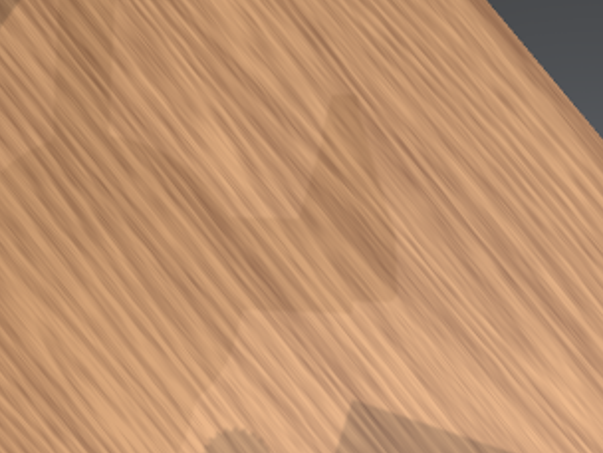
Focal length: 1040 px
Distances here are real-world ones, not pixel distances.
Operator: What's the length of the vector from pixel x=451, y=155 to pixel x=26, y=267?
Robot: ~15.1 cm.
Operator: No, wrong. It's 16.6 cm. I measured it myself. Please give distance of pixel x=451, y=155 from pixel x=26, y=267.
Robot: 16.6 cm.
